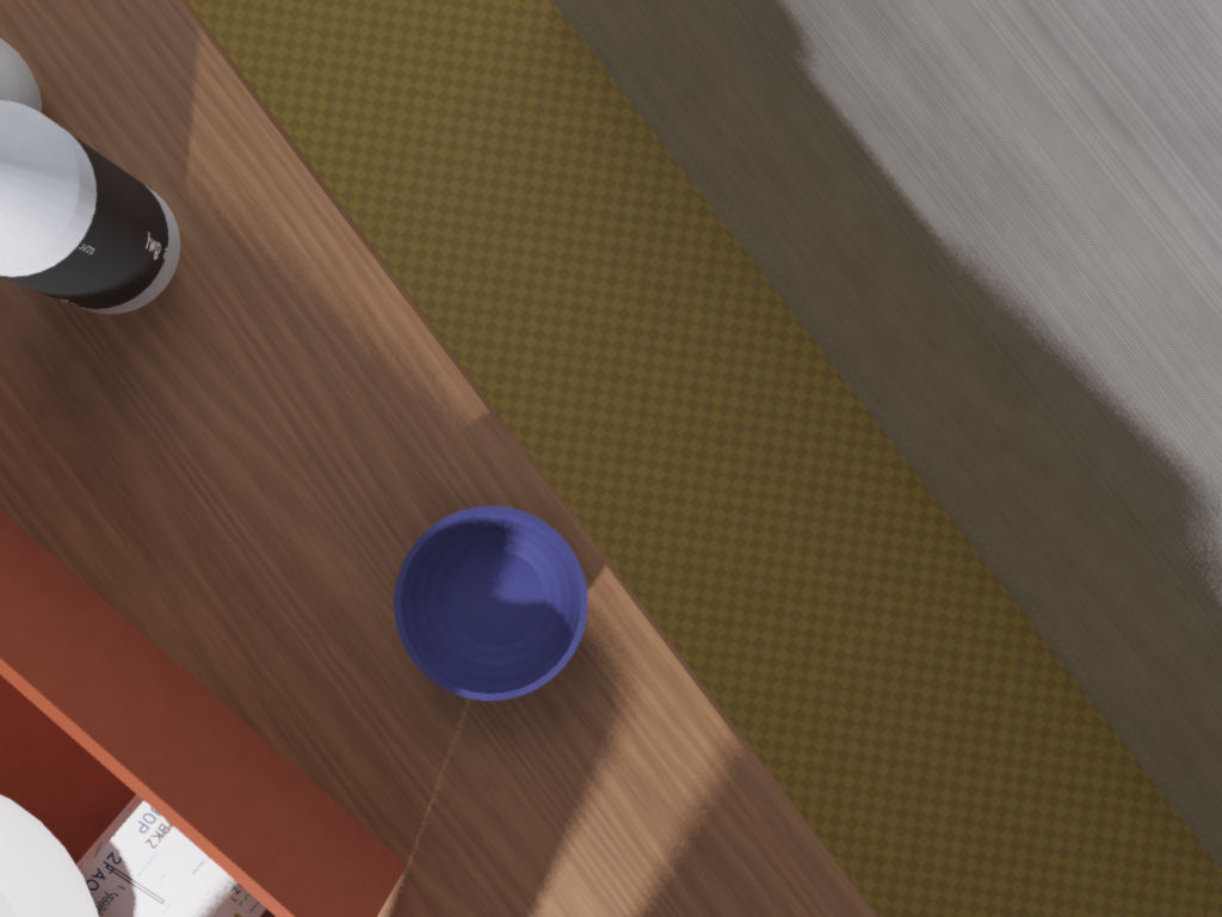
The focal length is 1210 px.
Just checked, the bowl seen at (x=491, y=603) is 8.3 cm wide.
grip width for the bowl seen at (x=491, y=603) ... 8.3 cm
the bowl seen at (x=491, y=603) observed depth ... 54.5 cm
